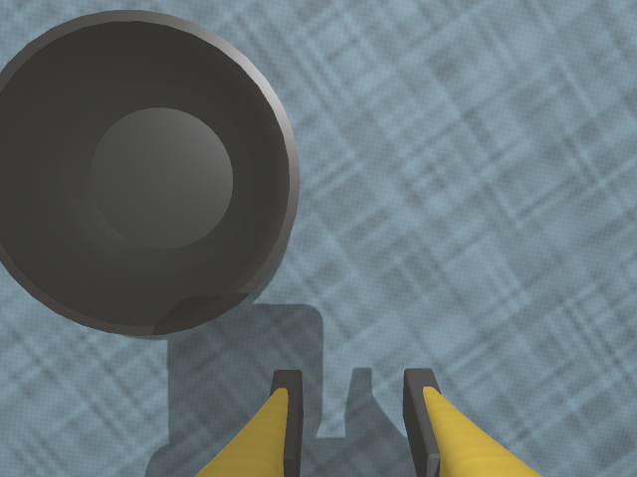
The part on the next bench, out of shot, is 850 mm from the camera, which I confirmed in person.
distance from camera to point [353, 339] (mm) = 182
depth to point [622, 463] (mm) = 194
